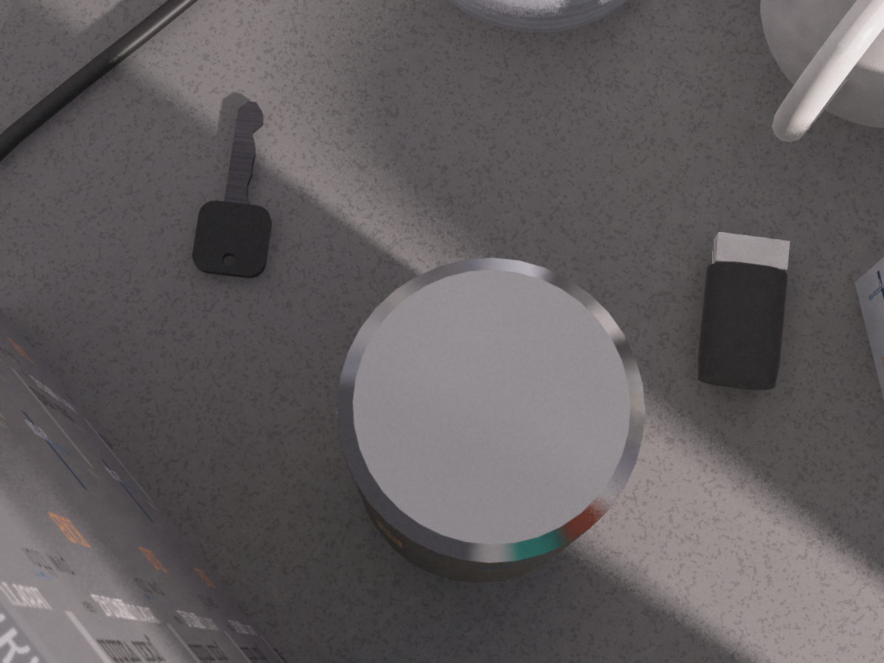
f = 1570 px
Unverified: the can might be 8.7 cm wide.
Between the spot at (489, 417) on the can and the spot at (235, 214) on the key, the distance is 15.3 cm.
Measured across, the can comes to 7.3 cm.
